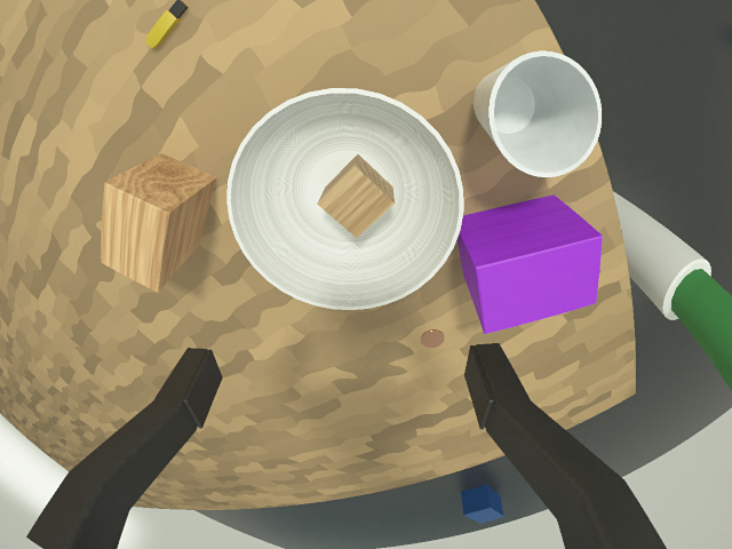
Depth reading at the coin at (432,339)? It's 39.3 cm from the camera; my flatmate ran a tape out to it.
39.3 cm
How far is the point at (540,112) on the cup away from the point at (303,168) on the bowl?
21.3 cm
